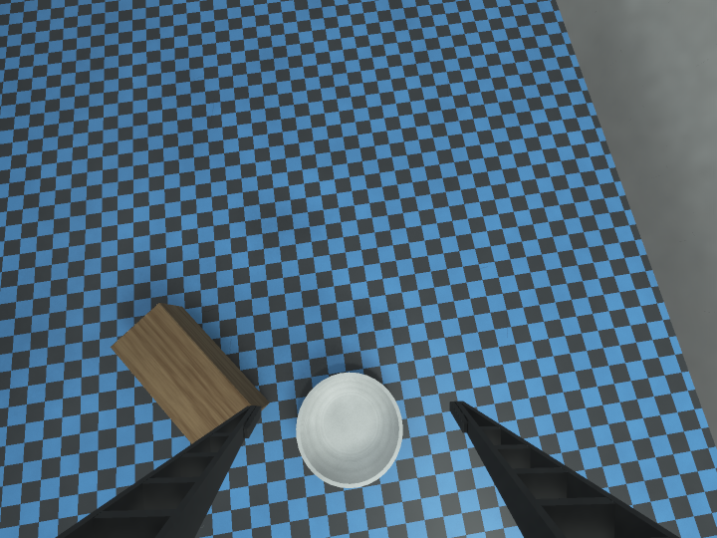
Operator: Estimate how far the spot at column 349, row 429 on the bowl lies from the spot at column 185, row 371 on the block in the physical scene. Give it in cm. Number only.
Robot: 14.3
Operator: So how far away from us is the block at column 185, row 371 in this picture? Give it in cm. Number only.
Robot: 25.4
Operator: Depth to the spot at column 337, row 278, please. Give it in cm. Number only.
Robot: 30.8
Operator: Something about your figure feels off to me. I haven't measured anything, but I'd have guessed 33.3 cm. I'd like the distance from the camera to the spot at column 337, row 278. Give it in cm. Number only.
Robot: 30.8
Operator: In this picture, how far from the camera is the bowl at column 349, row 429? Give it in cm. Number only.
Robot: 27.5
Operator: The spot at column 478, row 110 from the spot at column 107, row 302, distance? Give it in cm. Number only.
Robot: 42.5
